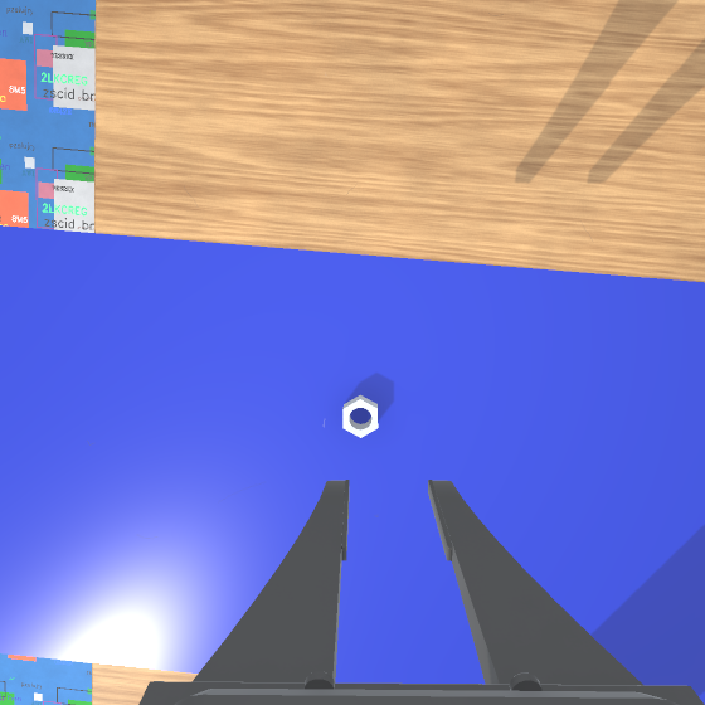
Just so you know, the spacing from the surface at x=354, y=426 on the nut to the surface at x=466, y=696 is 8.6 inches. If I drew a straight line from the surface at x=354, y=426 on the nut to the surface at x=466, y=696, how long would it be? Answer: 8.6 inches
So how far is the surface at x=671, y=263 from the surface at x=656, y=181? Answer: 2.2 inches
